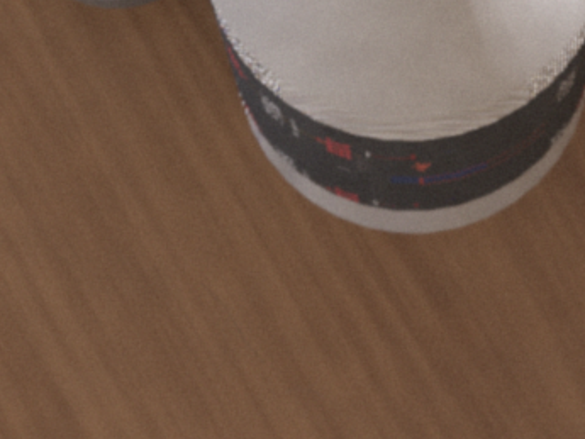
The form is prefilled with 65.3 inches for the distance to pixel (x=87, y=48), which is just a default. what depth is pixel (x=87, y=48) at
41.7 inches.
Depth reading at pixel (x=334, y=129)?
35.7 inches.
